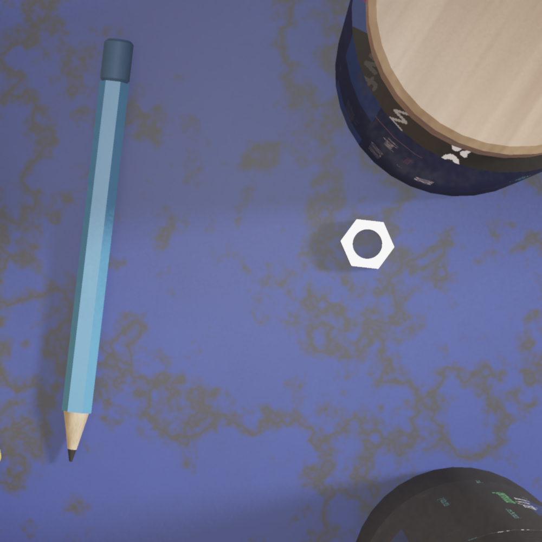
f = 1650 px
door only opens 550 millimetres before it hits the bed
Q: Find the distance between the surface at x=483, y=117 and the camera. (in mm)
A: 435 millimetres
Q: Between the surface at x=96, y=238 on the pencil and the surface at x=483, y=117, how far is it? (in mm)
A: 180 millimetres
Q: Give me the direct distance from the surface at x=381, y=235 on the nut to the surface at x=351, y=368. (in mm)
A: 48 millimetres
